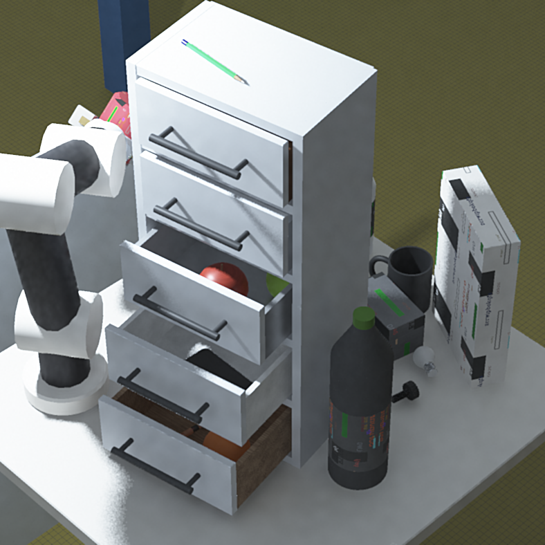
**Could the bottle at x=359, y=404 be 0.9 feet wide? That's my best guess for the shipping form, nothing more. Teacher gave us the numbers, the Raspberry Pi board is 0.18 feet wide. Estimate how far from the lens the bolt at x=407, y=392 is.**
8.9 feet

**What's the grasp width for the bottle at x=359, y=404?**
0.3 feet

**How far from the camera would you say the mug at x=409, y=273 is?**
9.5 feet

